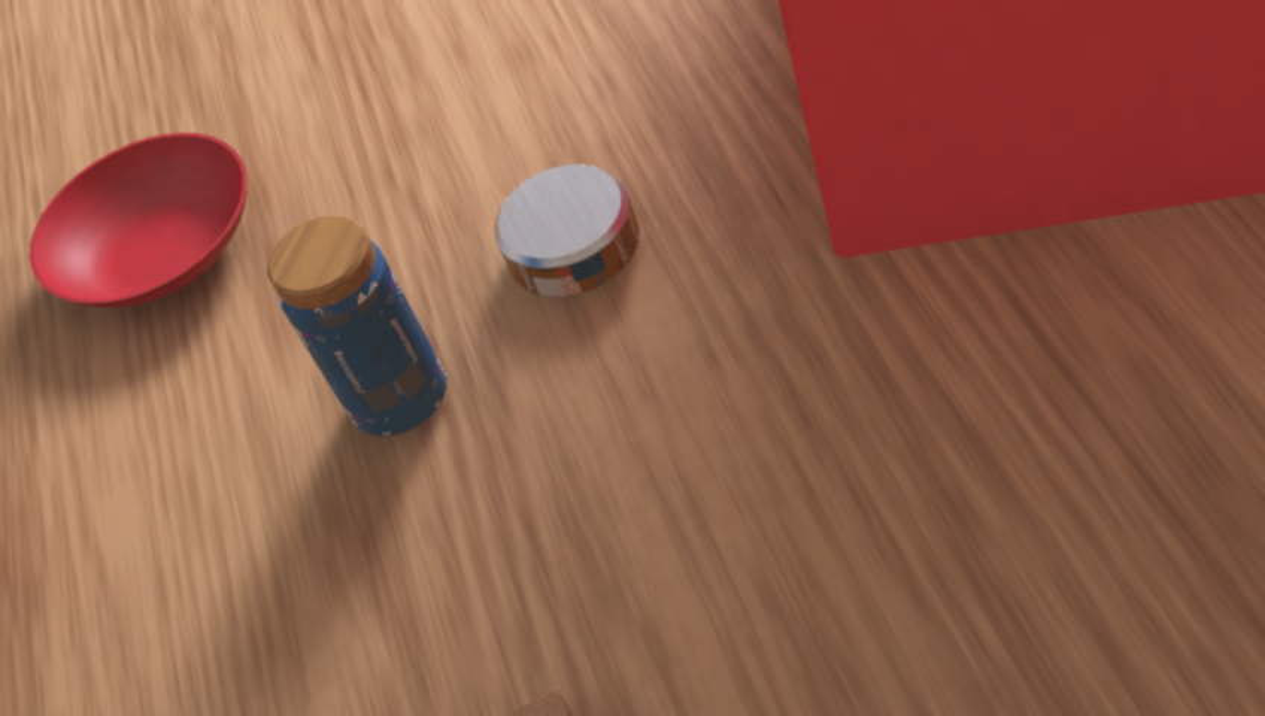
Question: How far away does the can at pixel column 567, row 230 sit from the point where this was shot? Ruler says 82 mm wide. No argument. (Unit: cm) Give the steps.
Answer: True size = 8.2 cm (your figure)
Edges: (502, 253), (631, 207)
Size in the image = sqrt((631 - 502)^2 + (253 - 207)^2) = 137 px
Focal length: about 1640 px
Distance from the camera = focal length * true size / size in the image = 1640 * 8.2 / 137 = 98.2 cm
